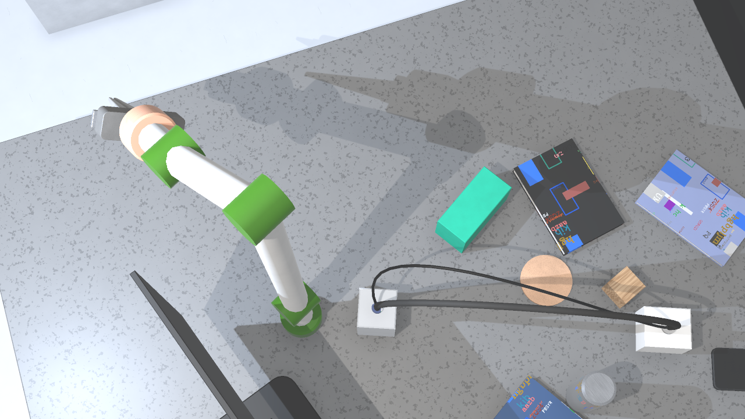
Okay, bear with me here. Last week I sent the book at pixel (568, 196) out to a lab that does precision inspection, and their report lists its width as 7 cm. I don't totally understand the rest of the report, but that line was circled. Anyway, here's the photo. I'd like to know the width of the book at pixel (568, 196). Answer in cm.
7

